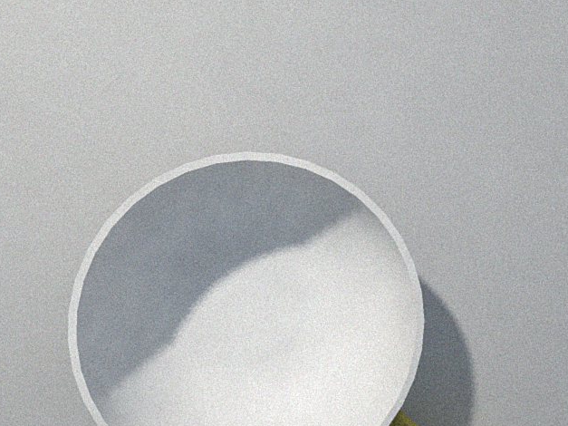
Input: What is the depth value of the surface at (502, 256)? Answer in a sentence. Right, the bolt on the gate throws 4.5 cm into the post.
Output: The surface at (502, 256) sits about 28.6 cm away.
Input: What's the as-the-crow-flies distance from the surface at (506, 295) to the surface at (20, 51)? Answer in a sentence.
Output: It's about 23.7 cm.
